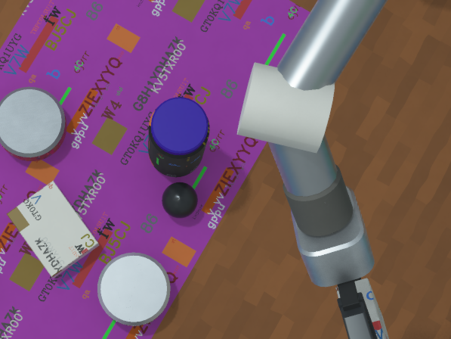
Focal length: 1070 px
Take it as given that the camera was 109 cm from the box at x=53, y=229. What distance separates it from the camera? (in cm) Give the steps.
Distance = 109.0 cm (your figure)
Answer: 109.0 cm
